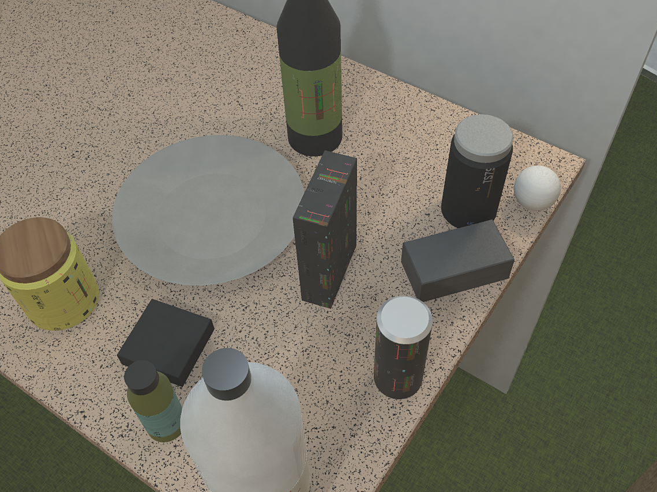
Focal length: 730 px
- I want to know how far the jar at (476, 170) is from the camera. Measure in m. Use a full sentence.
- Along the camera's viewing axis, the jar at (476, 170) is 0.812m out.
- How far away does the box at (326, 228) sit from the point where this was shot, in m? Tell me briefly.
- The scene depth at the box at (326, 228) is 0.721m.
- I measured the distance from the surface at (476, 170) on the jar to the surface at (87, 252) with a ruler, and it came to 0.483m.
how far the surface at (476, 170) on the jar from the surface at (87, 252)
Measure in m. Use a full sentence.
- The 3D distance between the surface at (476, 170) on the jar and the surface at (87, 252) comes to 0.483m.
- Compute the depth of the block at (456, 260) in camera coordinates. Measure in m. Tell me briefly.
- The block at (456, 260) sits 0.83m from the camera.
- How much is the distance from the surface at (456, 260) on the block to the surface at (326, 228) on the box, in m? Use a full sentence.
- Measured point to point, the surface at (456, 260) on the block and the surface at (326, 228) on the box are 0.189m apart.
